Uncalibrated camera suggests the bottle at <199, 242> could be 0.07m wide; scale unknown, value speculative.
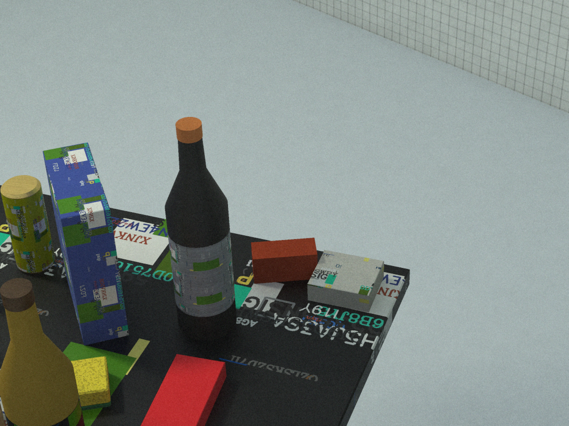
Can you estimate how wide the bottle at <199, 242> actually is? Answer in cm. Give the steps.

Depth ≈ 137.6 cm
Edge pixels: (167, 231), (229, 226)
Apparent span = √((229 − 167)² + (231 − 226)²) = 62 px
Focal length ≈ 1140 px
Physical span = depth × apparent span ÷ focal length = 137.6 × 62 ÷ 1140 = 7.5 cm
